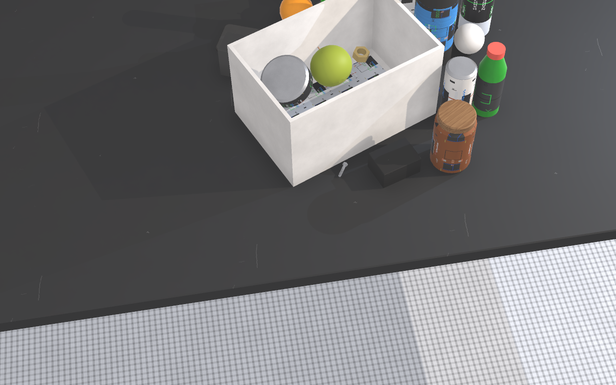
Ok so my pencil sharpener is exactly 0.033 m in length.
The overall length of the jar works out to 0.13 m.
